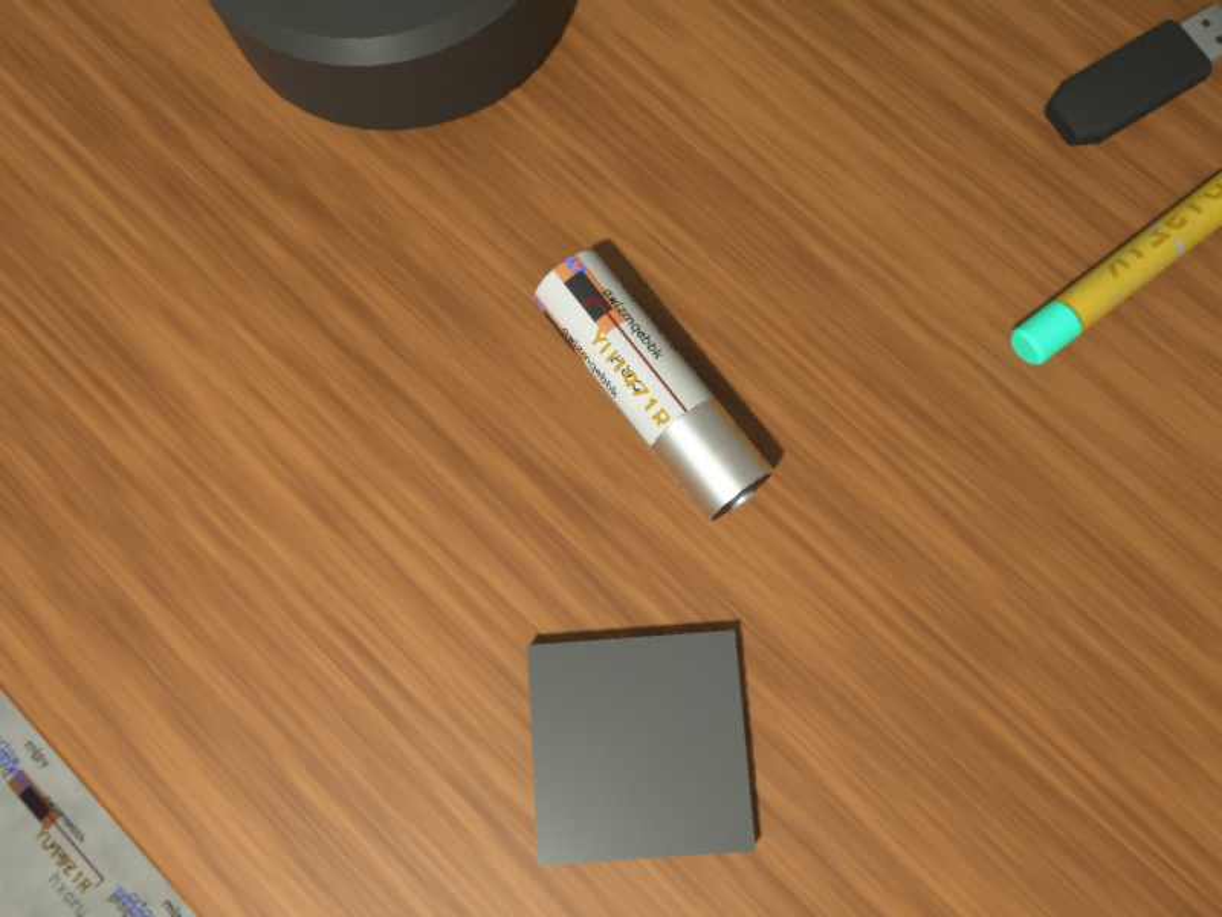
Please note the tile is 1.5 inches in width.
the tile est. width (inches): 1.5
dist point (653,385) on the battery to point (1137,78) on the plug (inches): 4.7
